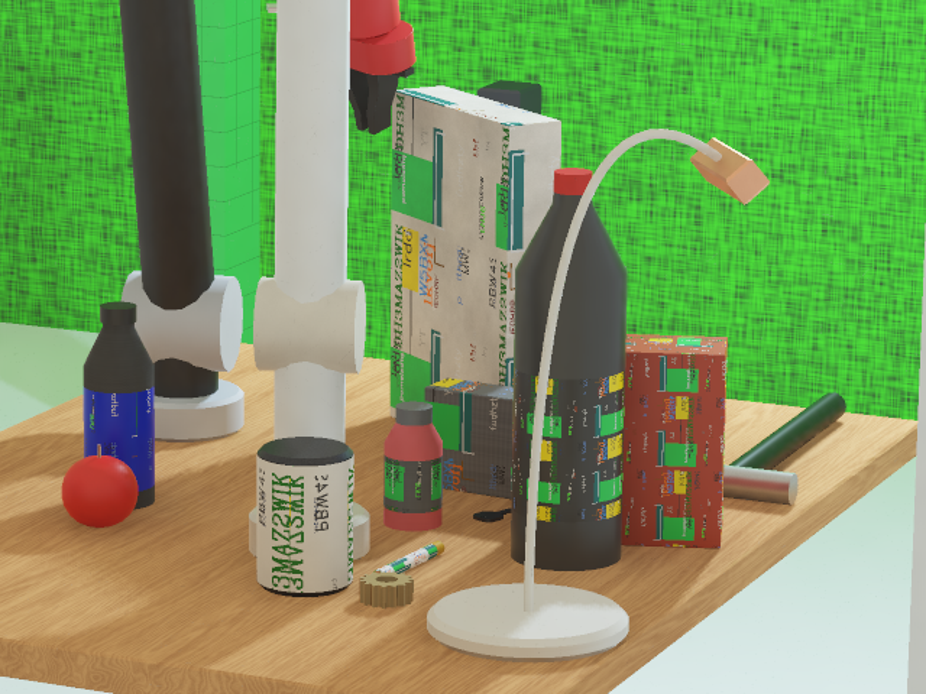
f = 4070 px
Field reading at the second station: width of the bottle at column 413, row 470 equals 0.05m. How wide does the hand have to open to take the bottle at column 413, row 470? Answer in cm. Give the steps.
True size ≈ 5.0 cm (your figure)
There's nothing to calculate: the width is 5.0 cm.
